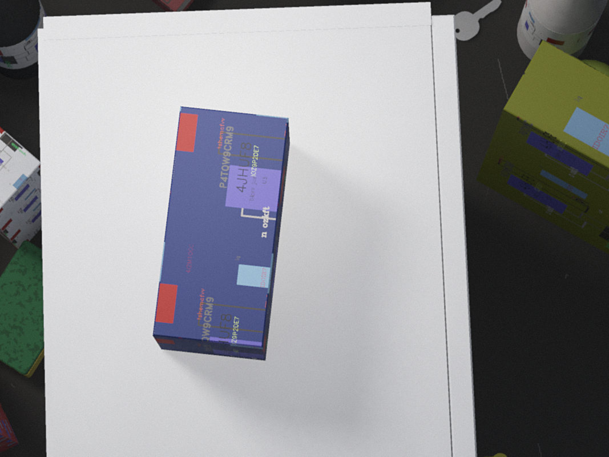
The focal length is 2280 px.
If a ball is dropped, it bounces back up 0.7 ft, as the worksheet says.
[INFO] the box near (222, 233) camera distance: 4.2 ft.
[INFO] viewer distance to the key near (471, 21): 6.3 ft.
